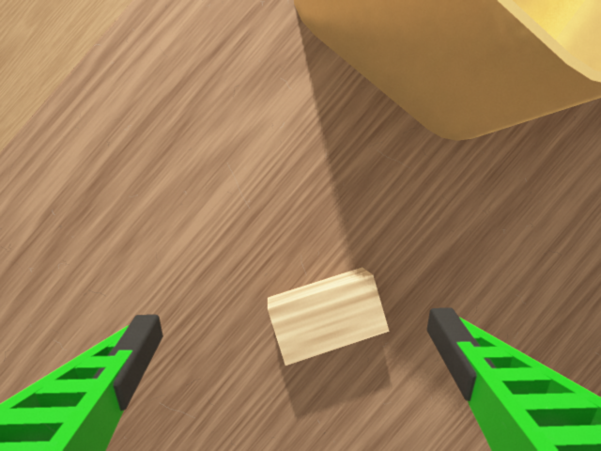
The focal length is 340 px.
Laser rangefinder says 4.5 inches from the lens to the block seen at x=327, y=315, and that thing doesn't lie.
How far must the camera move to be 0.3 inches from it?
4.2 inches.
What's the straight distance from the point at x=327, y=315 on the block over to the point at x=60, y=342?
3.8 inches.
